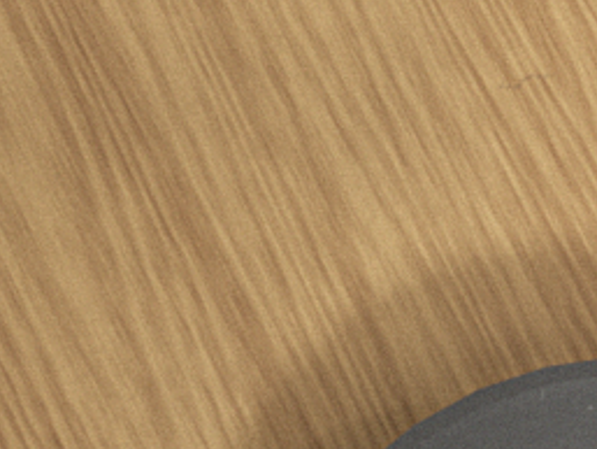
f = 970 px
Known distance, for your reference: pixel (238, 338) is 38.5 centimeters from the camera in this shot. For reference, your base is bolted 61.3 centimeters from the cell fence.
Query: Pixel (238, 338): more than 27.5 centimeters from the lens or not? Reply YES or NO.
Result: YES
